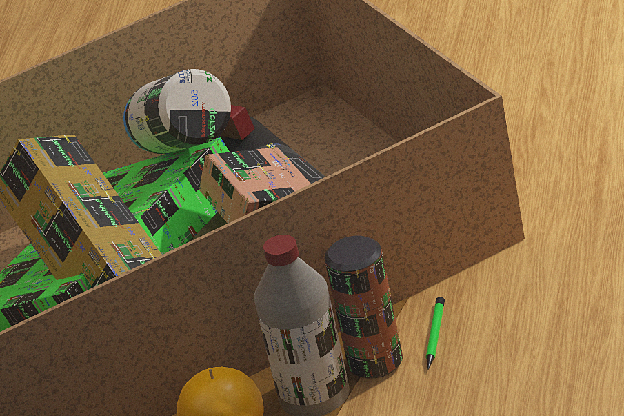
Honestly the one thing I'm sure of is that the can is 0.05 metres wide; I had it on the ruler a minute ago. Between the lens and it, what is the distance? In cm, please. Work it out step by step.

True size: about 5.0 cm, as given
Edge pixels: (335, 312), (392, 301)
Size in pixels = sqrt((392 - 335)^2 + (312 - 301)^2) = 58 px
Focal length: about 2630 px
Depth = focal length * true size / size in pixels = 2630 * 5.0 / 58 = 226.7 cm
